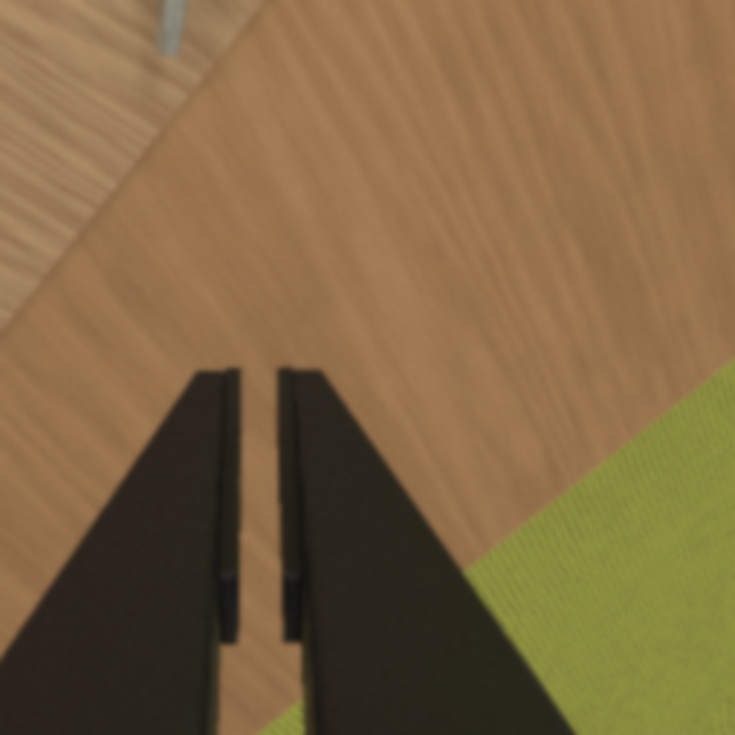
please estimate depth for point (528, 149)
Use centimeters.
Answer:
Depth: 48.4 centimetres.
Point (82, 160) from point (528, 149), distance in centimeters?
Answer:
Around 20.8 centimetres, point to point.
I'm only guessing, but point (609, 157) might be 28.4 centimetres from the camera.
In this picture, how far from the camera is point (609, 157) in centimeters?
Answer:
About 51.5 centimetres.
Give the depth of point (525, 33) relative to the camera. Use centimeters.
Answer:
Maybe 44.5 centimetres.
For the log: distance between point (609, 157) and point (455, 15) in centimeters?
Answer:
Close to 12.8 centimetres.
